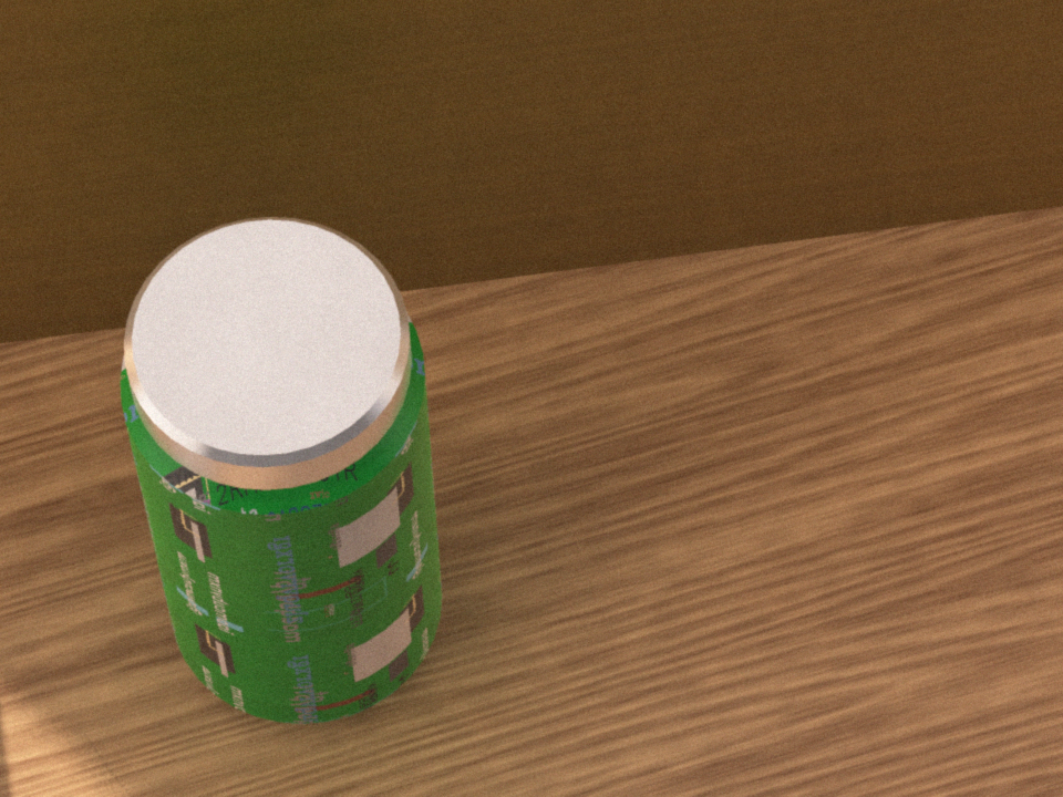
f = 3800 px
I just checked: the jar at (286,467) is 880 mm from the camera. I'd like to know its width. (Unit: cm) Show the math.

Depth = 88.0 cm (given)
Edge pixels: (139, 481), (431, 459)
Size in pixels = √((431 − 139)² + (481 − 459)²) = 293 px
Actual size = depth × size in pixels ÷ focal length = 88.0 × 293 ÷ 3800 = 6.8 cm
